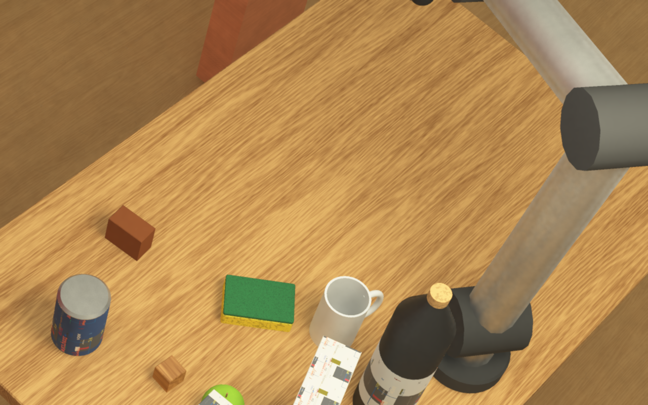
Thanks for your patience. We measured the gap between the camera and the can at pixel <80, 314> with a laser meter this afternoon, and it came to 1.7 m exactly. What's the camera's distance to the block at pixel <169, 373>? 1.8 m
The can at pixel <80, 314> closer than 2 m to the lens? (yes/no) Yes
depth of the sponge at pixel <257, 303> 1.8 m
